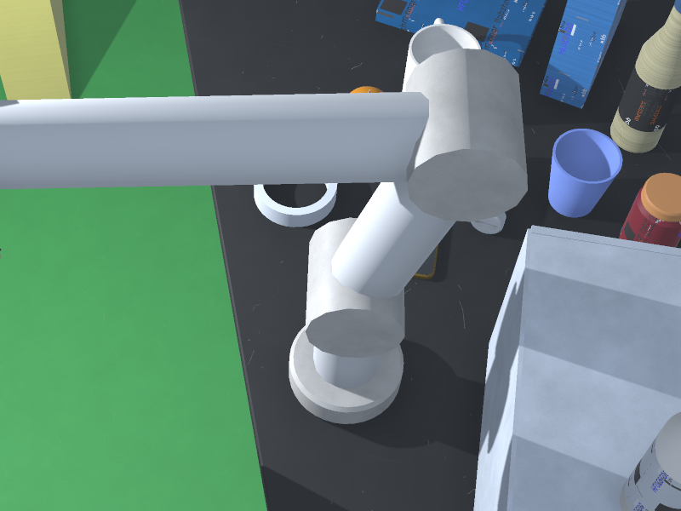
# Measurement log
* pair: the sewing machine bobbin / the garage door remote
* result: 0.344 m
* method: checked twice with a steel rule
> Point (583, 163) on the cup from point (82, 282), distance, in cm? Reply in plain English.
Roughly 114.4 cm.
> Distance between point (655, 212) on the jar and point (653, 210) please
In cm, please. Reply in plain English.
Roughly 0.3 cm.
